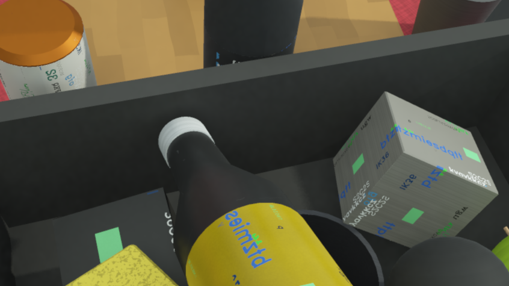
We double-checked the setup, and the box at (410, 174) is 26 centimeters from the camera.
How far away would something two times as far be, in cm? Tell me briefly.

That comes to 52 centimeters.

